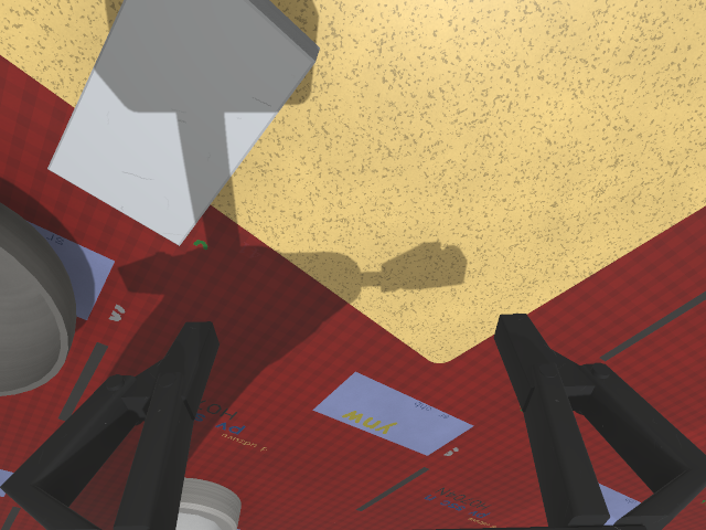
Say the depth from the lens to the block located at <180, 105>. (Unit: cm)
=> about 13.2 centimeters
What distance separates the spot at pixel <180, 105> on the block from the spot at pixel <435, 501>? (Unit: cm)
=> about 38.4 centimeters
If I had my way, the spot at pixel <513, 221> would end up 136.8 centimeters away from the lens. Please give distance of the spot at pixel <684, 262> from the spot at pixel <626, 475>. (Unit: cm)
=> about 23.6 centimeters
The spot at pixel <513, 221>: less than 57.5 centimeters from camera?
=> yes
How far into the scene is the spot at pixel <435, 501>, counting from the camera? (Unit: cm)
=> about 37.2 centimeters
